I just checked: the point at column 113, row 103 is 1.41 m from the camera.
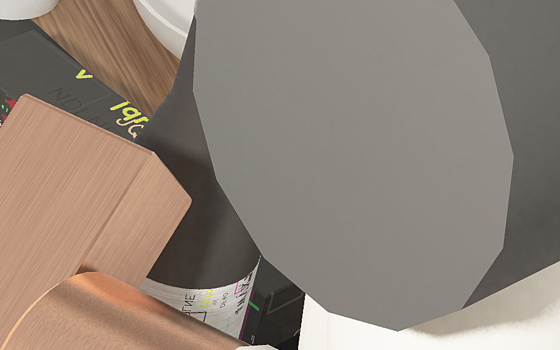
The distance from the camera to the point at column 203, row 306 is 1.151 m.
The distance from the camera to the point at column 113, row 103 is 1.41 m.
